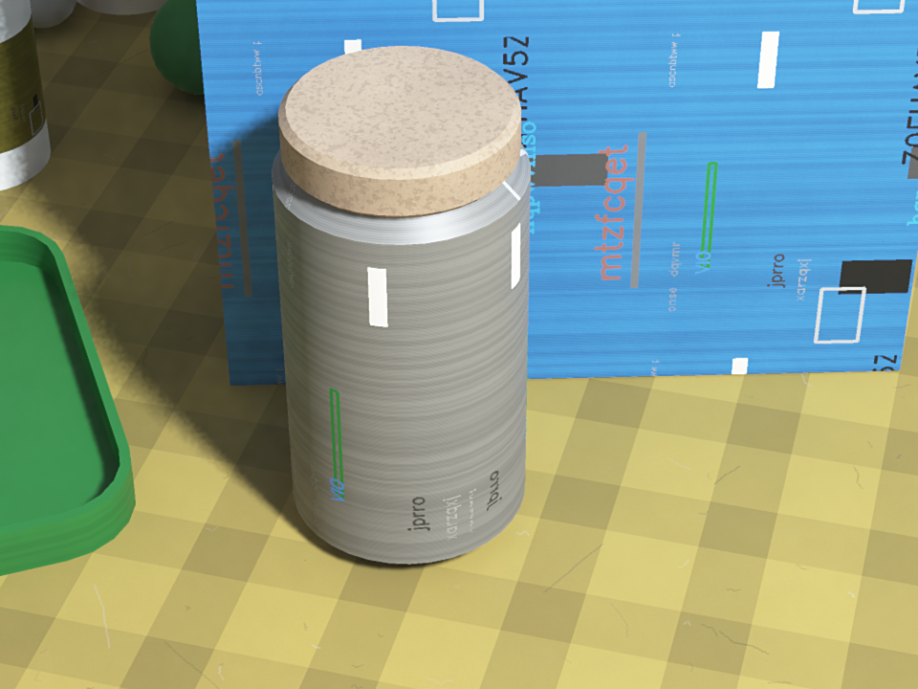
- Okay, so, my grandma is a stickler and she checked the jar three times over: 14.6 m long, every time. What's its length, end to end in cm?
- 14.6 m can't be right. It looks like about 14.6 centimeters.
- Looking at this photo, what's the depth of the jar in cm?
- 58.3 centimeters
